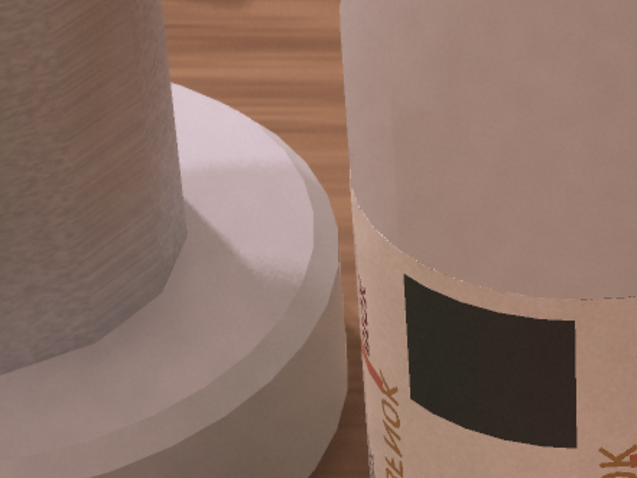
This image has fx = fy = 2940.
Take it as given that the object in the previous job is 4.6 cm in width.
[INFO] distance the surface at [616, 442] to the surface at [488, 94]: 5.1 cm.
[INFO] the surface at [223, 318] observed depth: 48.5 cm.
